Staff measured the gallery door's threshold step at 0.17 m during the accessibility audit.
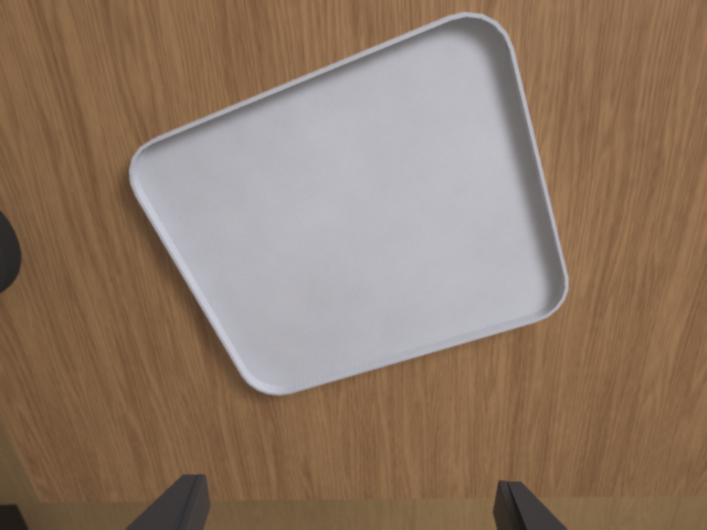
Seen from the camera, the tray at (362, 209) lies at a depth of 0.33 m.
